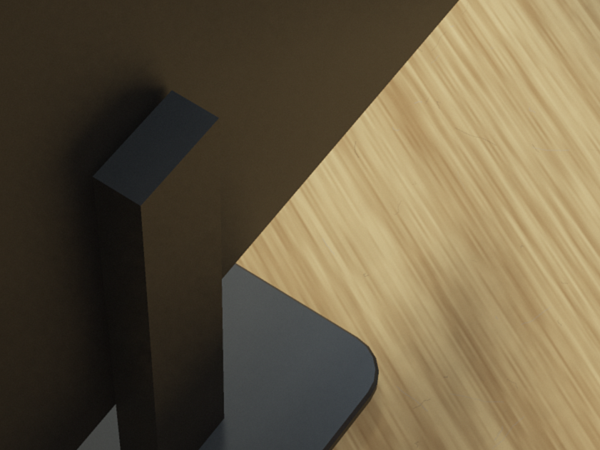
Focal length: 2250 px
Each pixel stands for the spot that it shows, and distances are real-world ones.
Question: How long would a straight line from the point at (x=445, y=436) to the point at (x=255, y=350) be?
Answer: Around 11.1 cm

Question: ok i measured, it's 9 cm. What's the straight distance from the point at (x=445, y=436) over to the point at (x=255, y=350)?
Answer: 9 cm

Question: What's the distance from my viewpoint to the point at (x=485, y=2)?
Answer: Around 109.4 cm

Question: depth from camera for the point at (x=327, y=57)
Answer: Around 90.3 cm

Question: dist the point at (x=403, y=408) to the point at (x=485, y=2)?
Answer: Around 22.8 cm

